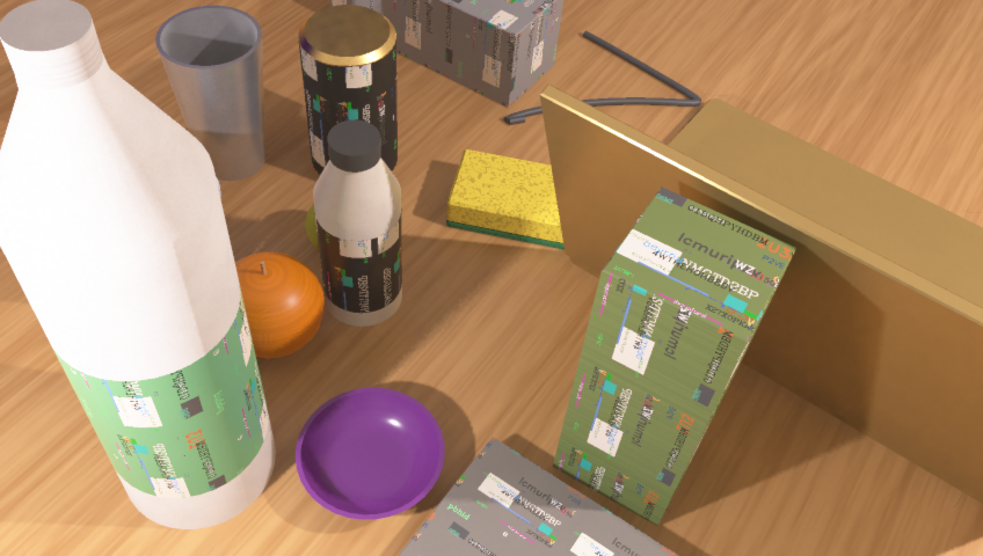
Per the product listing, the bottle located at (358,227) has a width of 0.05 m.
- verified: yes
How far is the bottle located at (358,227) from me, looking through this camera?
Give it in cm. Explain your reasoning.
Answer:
Physical size ≈ 5.0 cm, as given
Opposite edges: (316, 224), (400, 221)
Apparent size = √((400 − 316)² + (224 − 221)²) = 84 px
Focal length ≈ 940 px
Distance from the camera = focal length × physical size / apparent size = 940 × 5.0 / 84 = 56.0 cm
